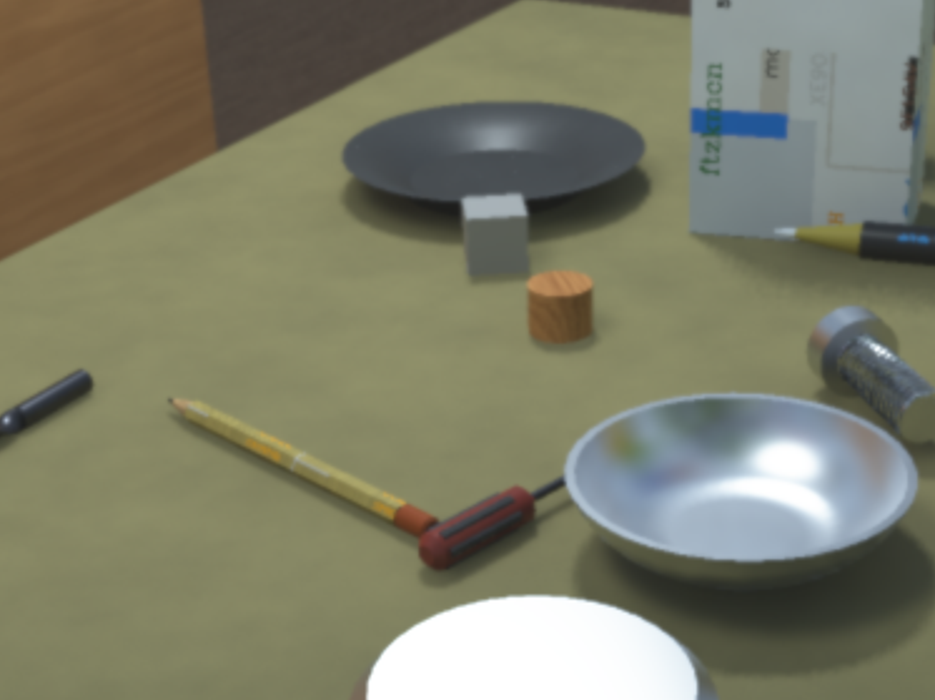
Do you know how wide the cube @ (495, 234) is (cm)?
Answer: Around 2.6 cm
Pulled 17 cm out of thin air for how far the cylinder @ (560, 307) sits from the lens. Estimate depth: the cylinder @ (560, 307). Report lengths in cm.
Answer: Around 75.1 cm
